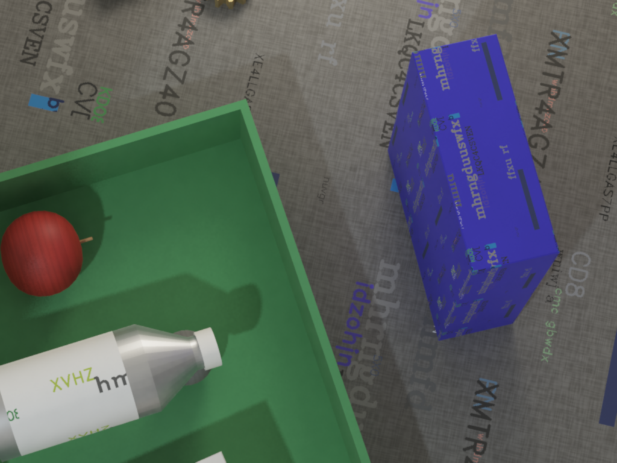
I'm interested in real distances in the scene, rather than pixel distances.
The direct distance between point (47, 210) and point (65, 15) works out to 0.17 meters.
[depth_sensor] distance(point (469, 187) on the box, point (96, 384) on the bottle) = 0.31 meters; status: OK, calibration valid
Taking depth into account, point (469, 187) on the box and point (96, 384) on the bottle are 0.31 meters apart.
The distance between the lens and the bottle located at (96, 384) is 1.31 meters.
